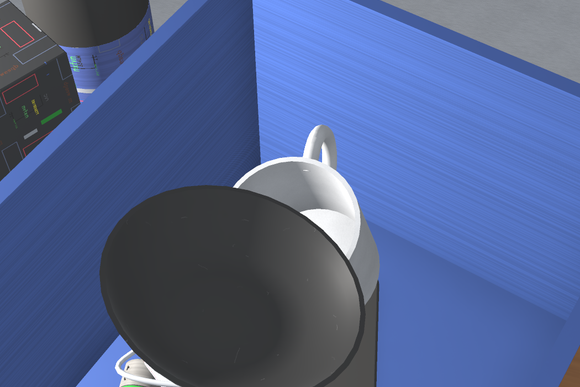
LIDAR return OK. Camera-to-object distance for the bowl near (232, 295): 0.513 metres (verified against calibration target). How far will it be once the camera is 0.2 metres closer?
It works out to 0.313 metres.
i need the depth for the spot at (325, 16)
The depth is 0.595 metres.
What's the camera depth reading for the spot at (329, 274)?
0.521 metres from the camera.
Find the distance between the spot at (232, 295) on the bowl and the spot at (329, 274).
I get 0.055 metres.
